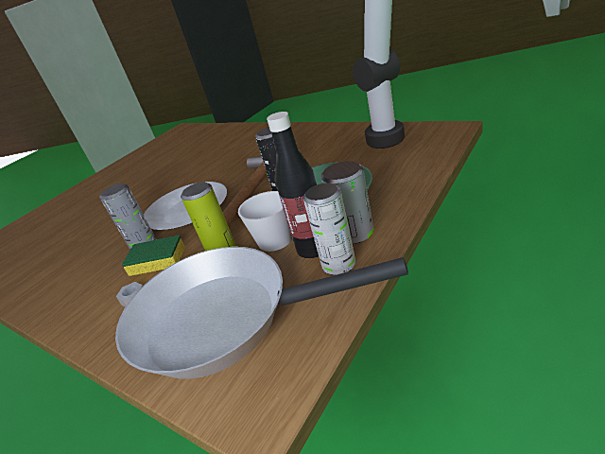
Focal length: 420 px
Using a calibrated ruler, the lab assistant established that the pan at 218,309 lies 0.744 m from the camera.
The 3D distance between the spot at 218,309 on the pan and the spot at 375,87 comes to 0.684 m.
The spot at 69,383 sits 1.853 m from the camera.
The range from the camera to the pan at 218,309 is 0.744 m.
